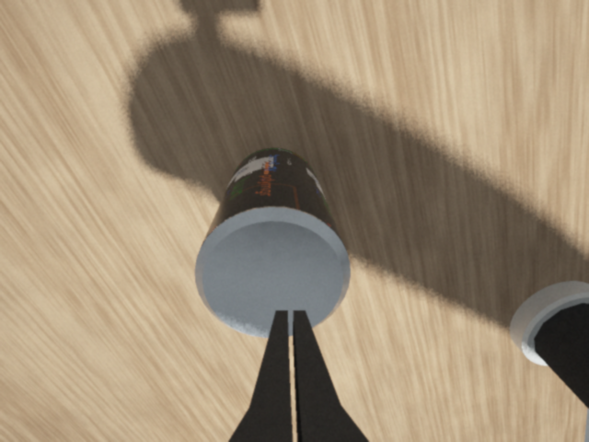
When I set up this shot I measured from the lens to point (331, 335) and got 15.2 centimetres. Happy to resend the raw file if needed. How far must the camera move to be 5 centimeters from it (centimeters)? 10.2
